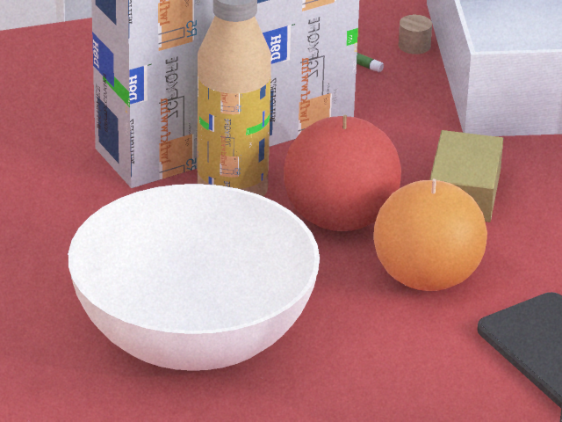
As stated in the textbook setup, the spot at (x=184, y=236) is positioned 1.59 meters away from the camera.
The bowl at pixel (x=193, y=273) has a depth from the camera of 1.59 meters.
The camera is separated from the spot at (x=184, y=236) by 1.59 meters.
